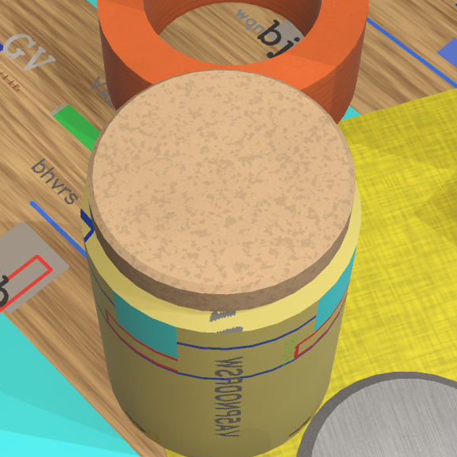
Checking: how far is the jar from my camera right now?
about 353 millimeters
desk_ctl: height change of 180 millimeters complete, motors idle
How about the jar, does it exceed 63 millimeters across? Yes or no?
yes
